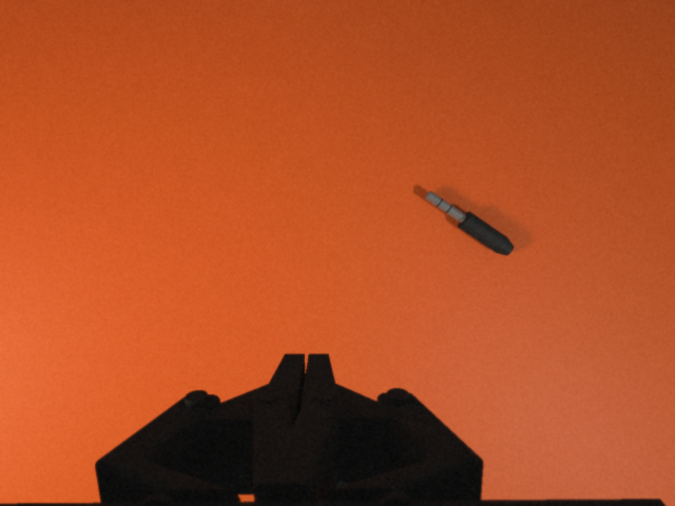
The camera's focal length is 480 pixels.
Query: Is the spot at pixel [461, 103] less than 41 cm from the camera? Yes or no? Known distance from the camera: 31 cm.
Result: yes
